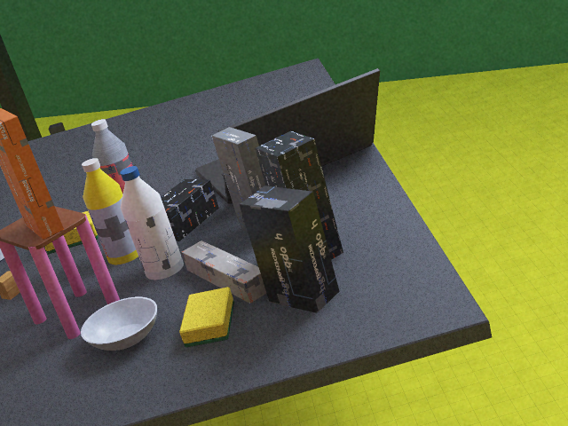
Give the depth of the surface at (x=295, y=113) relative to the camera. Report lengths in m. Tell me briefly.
Depth: 1.6 meters.
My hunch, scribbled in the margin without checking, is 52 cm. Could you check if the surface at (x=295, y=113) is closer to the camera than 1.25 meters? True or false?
false
